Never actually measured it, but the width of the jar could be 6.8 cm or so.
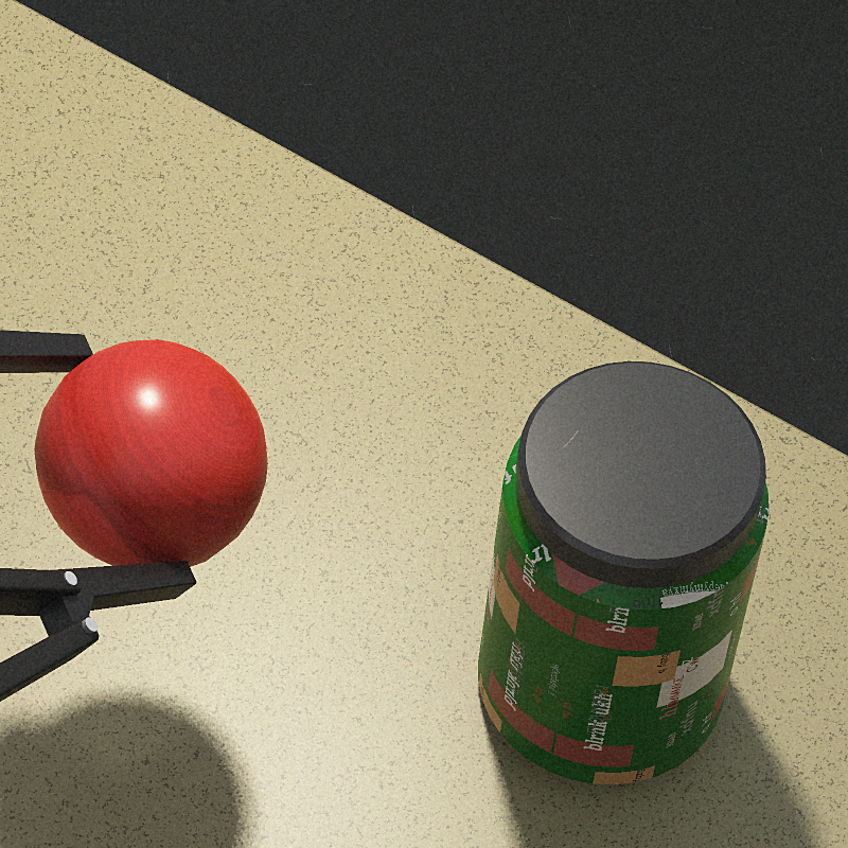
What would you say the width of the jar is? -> 7.8 cm or so.
